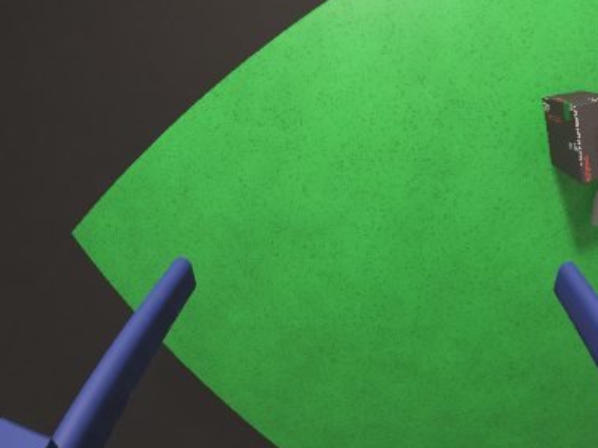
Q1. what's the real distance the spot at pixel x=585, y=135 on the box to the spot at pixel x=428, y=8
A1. 6.7 in.

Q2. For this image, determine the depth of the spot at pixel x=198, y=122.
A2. 14.9 in.

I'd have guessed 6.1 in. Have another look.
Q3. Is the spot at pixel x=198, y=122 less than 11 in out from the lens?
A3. No.

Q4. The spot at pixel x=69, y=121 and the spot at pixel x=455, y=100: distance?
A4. 52.9 in.

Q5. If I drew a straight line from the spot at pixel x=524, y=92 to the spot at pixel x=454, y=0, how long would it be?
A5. 4.1 in.

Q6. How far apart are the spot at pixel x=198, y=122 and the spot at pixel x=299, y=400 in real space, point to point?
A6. 14.1 in.

